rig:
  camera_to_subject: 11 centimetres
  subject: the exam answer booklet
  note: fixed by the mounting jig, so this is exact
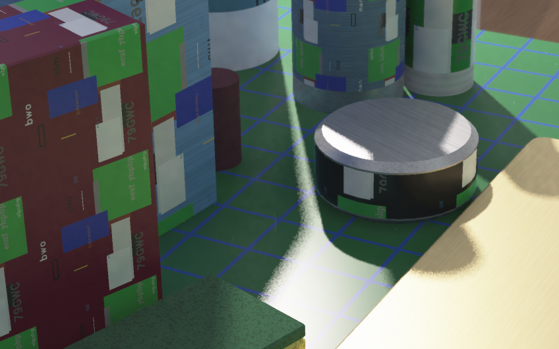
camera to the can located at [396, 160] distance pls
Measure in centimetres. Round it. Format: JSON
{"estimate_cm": 73}
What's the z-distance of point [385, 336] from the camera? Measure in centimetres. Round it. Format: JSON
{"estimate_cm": 63}
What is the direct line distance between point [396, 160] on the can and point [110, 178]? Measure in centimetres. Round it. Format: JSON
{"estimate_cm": 18}
